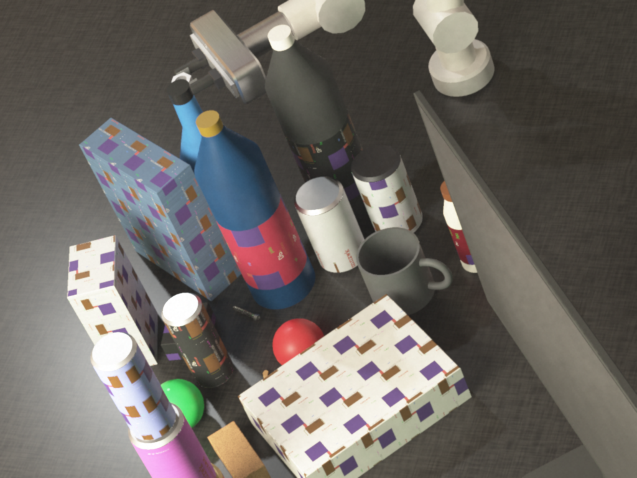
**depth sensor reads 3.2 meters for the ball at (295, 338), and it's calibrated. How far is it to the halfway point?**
1.6 meters

